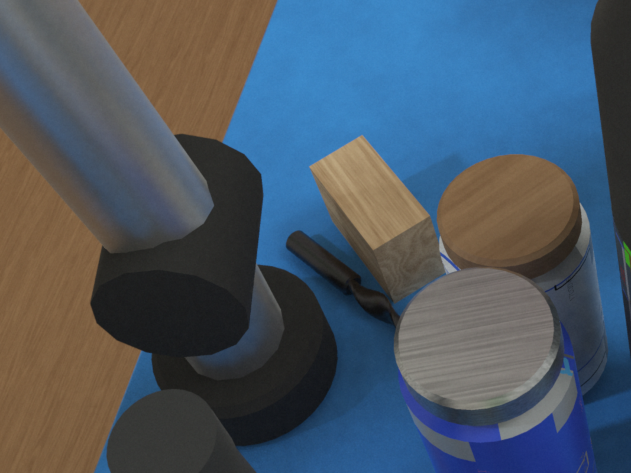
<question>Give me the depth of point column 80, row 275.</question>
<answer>Approximately 185.1 cm.</answer>
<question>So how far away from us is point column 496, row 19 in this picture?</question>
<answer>Around 69.5 cm.</answer>
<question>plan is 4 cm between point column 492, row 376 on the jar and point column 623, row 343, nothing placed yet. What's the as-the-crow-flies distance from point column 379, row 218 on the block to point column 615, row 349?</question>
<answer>Looks like 12.4 cm.</answer>
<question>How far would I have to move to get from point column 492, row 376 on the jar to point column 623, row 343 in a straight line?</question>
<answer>roughly 18.3 cm</answer>
